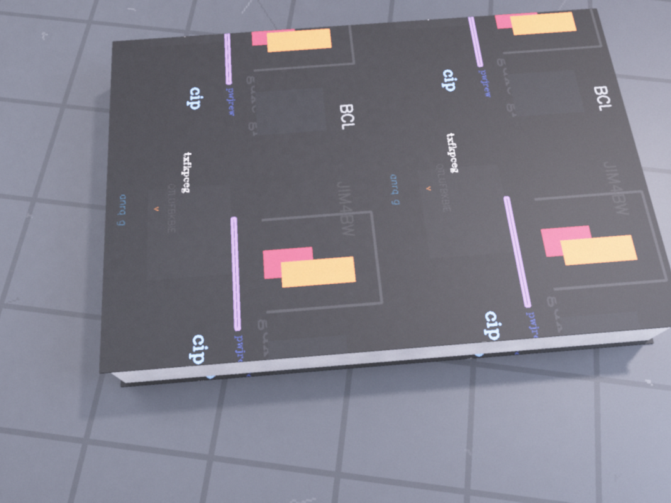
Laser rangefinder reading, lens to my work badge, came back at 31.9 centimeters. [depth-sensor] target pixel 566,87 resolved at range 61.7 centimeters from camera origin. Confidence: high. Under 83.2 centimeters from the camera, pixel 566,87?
Yep.
